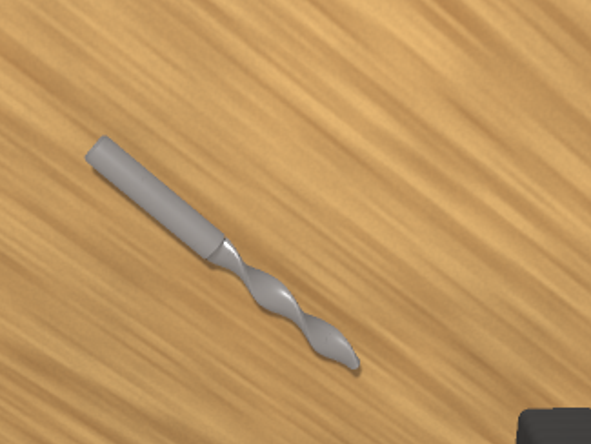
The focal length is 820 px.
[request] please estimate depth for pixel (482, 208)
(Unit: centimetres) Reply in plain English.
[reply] Along the camera's viewing axis, pixel (482, 208) is 16.4 centimetres out.
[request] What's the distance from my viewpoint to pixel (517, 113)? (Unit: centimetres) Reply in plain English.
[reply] Seen from the camera, pixel (517, 113) lies at a depth of 15.7 centimetres.
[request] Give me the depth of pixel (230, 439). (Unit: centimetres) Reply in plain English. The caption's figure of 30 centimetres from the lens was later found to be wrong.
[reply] The range from the camera to pixel (230, 439) is 18.2 centimetres.
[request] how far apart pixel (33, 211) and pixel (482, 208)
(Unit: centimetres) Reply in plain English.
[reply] Taking depth into account, pixel (33, 211) and pixel (482, 208) are 8.9 centimetres apart.
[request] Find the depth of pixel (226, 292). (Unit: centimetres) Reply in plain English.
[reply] Along the camera's viewing axis, pixel (226, 292) is 16.9 centimetres out.
